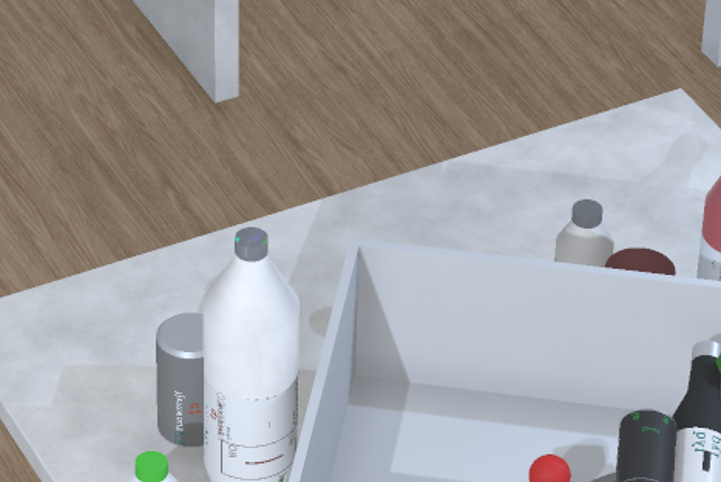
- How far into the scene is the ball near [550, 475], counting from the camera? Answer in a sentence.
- The camera is separated from the ball near [550, 475] by 338 cm.
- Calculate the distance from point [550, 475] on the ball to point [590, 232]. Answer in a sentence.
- The direct distance between point [550, 475] on the ball and point [590, 232] works out to 30 cm.
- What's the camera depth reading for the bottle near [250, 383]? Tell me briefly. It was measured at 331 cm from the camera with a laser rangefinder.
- The bottle near [250, 383] is at a depth of 331 cm.
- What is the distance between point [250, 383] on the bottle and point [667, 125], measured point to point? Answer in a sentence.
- The distance from point [250, 383] on the bottle to point [667, 125] is 78 cm.
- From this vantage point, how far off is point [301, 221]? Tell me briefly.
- The camera sees point [301, 221] at a depth of 377 cm.
